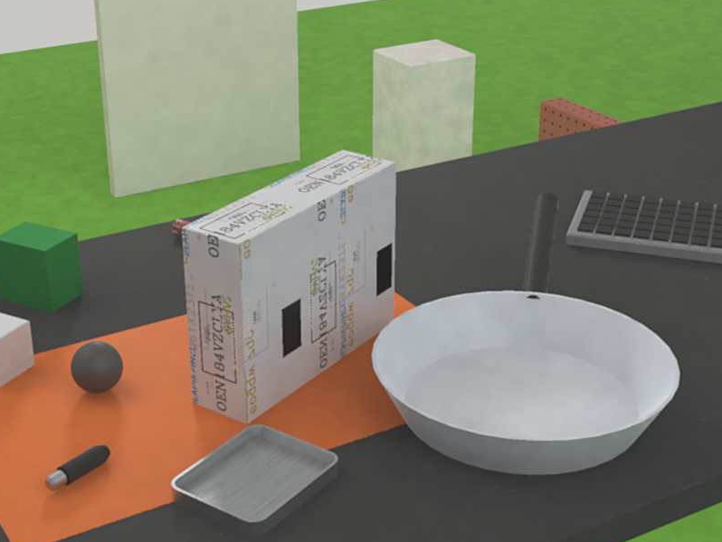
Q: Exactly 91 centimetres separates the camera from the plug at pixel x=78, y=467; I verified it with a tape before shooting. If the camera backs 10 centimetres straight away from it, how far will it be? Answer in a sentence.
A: Going by the figure you gave, it's 101 centimetres.
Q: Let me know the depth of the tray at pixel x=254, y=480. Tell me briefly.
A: Depth: 91.3 centimetres.
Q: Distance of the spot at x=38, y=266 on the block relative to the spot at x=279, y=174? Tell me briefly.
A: 297.4 centimetres
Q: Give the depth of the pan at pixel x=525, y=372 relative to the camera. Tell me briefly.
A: Depth: 105.5 centimetres.
